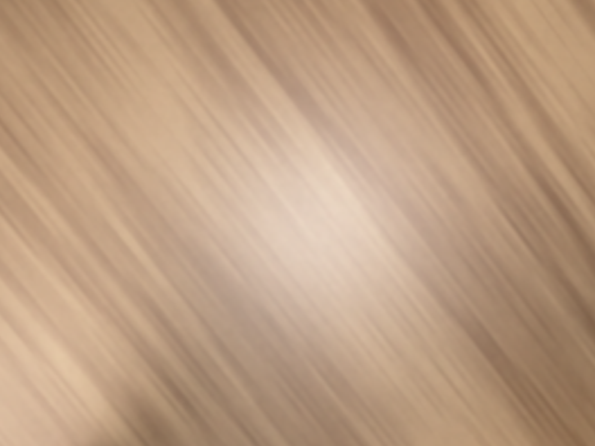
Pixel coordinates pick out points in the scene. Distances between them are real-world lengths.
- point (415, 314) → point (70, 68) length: 0.06 m.
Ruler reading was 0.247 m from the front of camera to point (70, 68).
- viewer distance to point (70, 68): 0.247 m.
